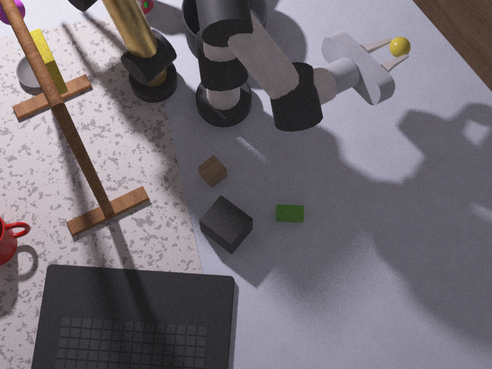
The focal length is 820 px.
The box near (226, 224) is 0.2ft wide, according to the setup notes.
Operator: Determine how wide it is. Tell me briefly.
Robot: 0.2ft
